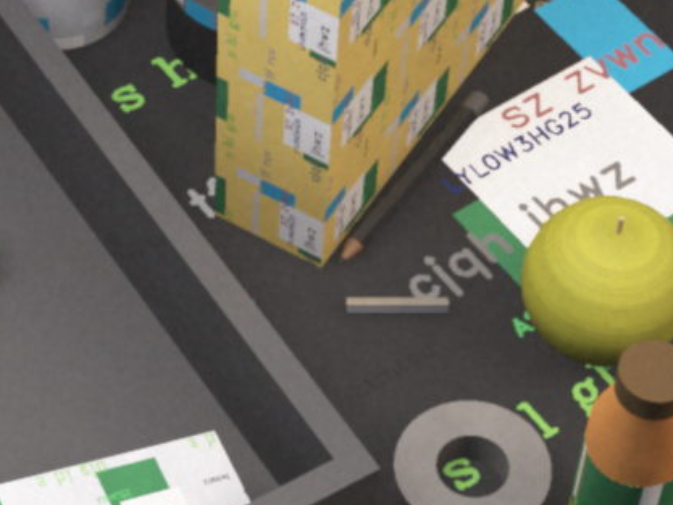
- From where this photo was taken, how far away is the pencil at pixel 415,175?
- 48.5 inches
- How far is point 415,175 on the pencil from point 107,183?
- 6.2 inches
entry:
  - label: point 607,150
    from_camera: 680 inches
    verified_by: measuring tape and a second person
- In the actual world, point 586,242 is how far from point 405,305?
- 3.9 inches
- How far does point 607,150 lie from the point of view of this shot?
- It looks closer to 49.6 inches, so I'd double-check that 680 inches.
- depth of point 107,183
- 45.7 inches
